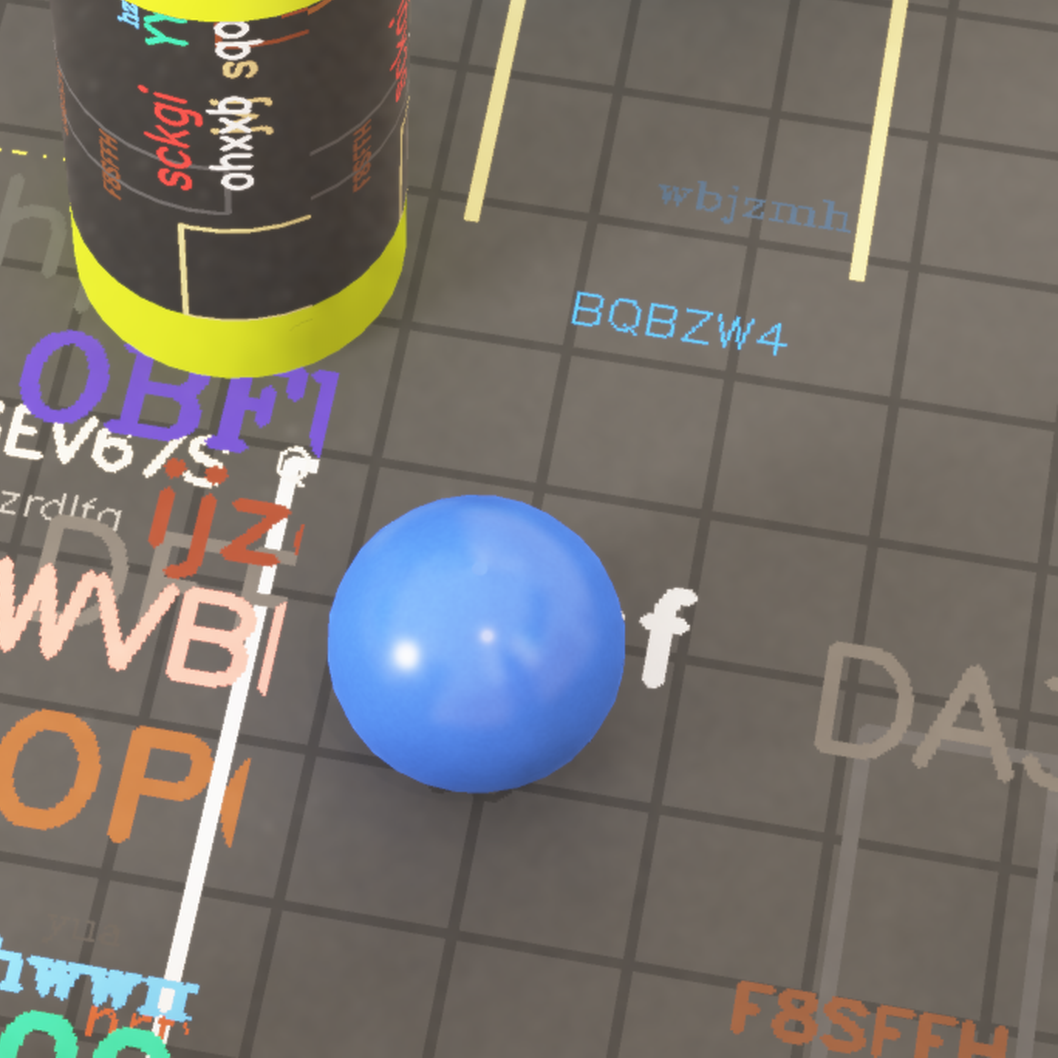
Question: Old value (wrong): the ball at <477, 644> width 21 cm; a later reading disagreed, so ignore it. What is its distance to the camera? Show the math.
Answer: Real size ≈ 3.9 cm
Opposite edges: (328, 644), (624, 644)
Size in pixels = 624 - 328 = 296 px
Focal length ≈ 4400 px
Distance = focal length · real size / size in pixels = 4400 · 3.9 / 296 = 58.0 cm
